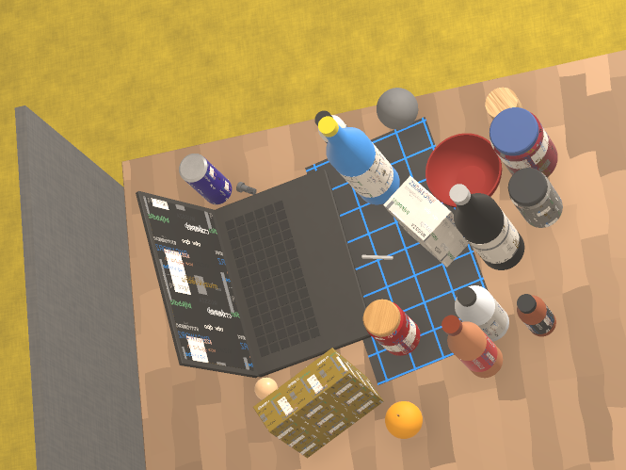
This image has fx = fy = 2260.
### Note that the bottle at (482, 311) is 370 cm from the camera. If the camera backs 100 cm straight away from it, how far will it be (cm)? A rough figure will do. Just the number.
470

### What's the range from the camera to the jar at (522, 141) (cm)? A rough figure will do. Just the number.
375

